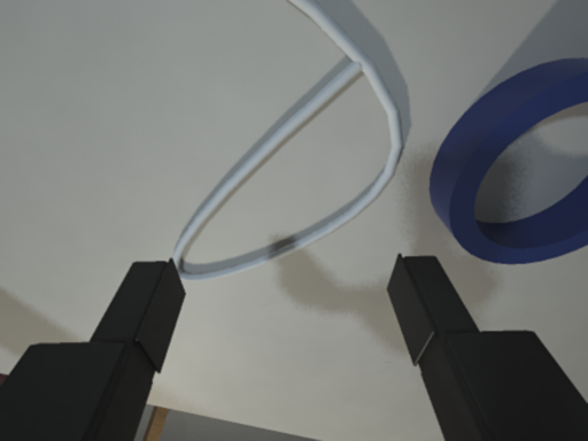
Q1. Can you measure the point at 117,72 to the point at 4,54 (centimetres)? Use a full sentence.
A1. Measured in 3D, the distance from the point at 117,72 to the point at 4,54 is 4.5 centimeters.

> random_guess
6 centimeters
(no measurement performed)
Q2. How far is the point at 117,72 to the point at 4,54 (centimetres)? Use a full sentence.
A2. The vector from the point at 117,72 to the point at 4,54 has a length of 4.5 centimeters.

